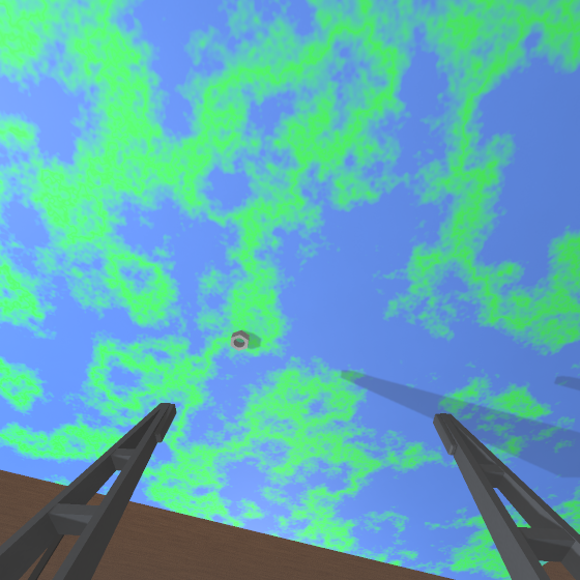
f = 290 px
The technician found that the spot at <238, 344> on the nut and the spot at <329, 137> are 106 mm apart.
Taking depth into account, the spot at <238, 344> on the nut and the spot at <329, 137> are 106 mm apart.
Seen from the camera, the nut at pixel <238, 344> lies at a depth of 154 mm.
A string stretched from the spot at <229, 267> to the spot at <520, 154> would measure 130 mm.
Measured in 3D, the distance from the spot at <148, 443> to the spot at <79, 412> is 128 mm.
